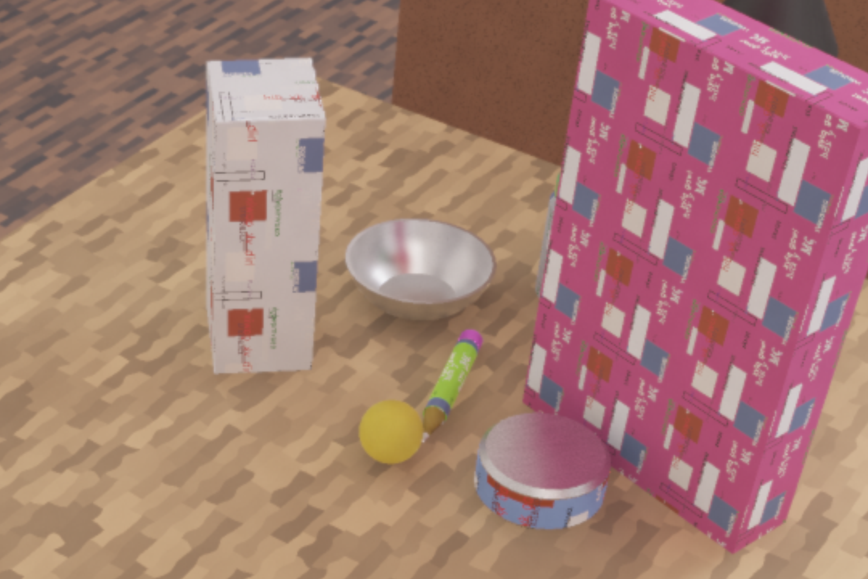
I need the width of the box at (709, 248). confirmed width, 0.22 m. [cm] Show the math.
Physical size = 22.0 cm (from the question)
So the width is 22.0 cm.
